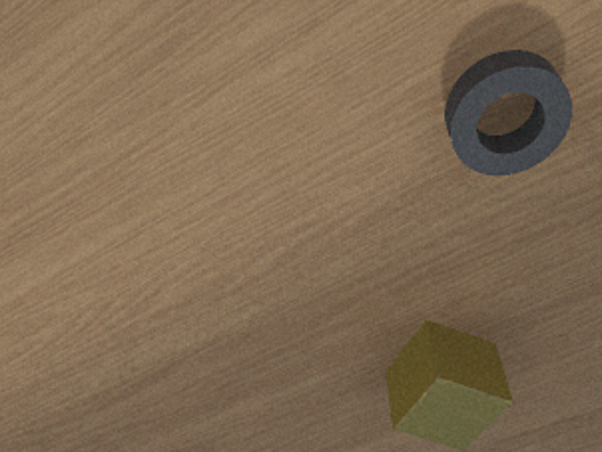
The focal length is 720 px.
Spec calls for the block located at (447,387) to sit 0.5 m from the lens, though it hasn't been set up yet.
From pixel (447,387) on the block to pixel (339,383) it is 0.1 m.
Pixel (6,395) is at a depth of 0.5 m.
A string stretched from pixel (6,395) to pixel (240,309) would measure 0.19 m.
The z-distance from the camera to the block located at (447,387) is 0.43 m.
